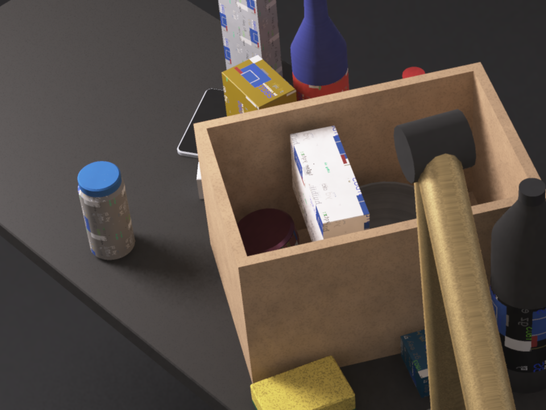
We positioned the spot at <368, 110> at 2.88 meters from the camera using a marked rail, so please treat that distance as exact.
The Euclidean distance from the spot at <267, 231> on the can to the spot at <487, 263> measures 0.39 meters.
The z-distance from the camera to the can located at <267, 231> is 2.9 meters.
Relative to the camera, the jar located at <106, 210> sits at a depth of 2.93 meters.
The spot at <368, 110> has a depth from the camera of 2.88 meters.
